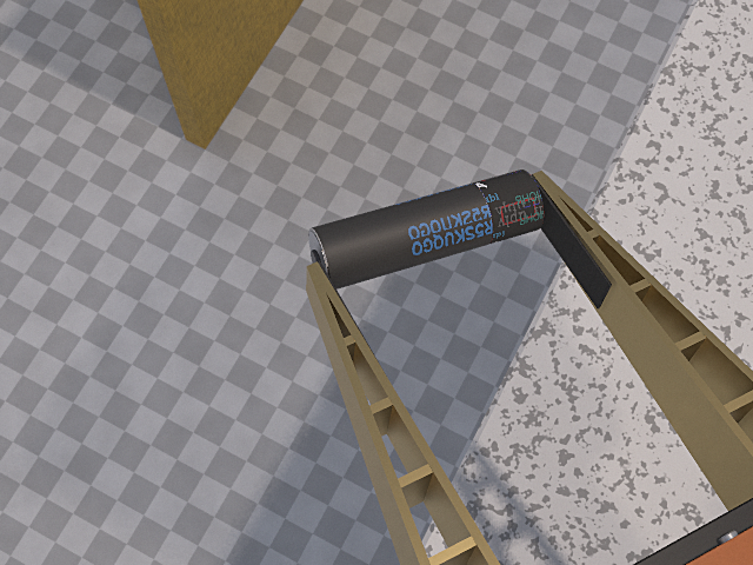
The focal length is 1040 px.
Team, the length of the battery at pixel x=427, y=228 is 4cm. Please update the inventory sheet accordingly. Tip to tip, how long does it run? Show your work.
Actual size ≈ 4.0 cm (as stated)
No estimate is needed, so the answer is 4.0 cm.
